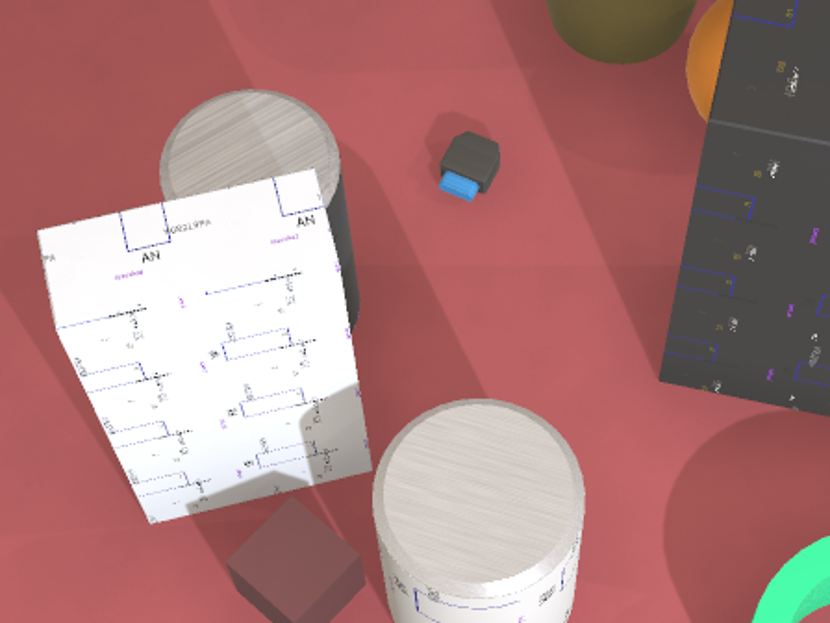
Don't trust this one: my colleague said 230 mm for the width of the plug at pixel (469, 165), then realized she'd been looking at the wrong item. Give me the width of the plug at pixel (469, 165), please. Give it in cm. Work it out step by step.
Depth ≈ 84.0 cm
Opposite edges: (445, 153), (493, 177)
Apparent size = √((493 - 445)² + (177 - 153)²) = 54 px
Focal length ≈ 1960 px
True size = depth × apparent size / focal length = 84.0 × 54 / 1960 = 2.3 cm
